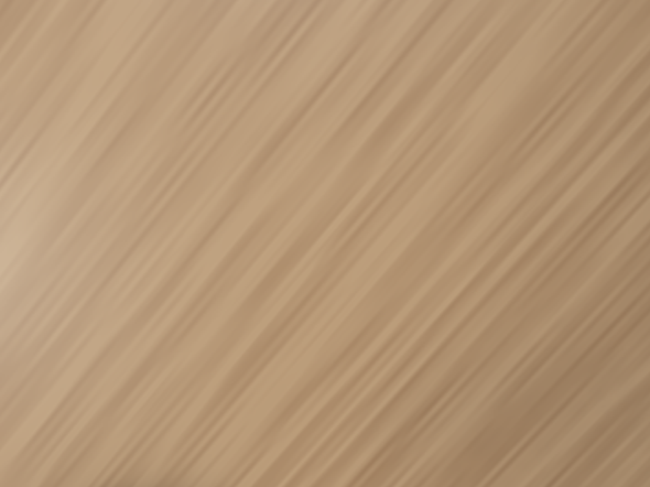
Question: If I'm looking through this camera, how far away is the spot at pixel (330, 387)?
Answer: 0.18 m

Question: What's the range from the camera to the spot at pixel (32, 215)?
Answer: 0.168 m

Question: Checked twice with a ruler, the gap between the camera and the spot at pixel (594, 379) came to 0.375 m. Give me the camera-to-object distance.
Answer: 0.375 m

